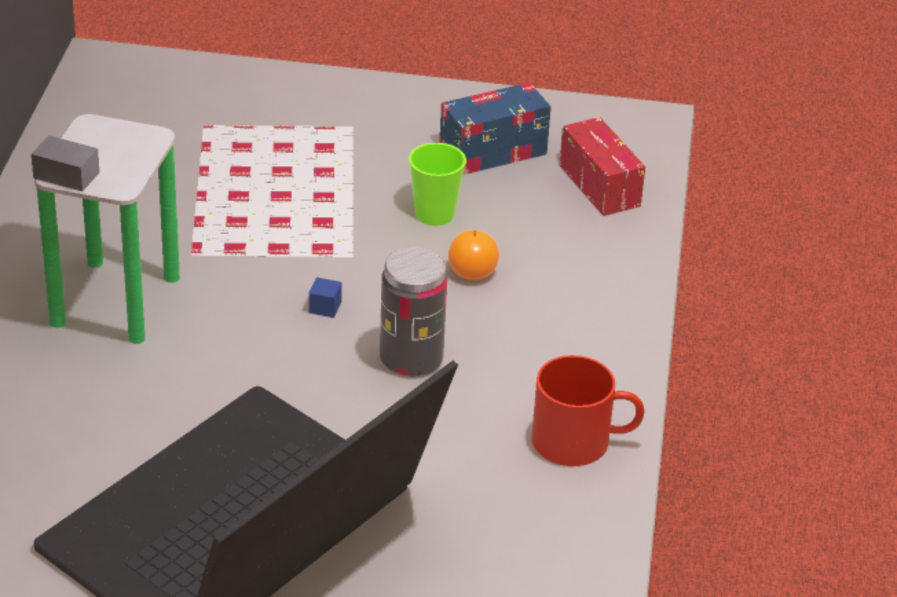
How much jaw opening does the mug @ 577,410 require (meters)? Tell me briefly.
Roughly 0.12 metres.
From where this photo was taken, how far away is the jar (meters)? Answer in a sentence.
The depth is 2.52 metres.
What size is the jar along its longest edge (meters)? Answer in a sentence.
I'd say 0.16 metres.
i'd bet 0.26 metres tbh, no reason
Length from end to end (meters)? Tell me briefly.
around 0.16 metres
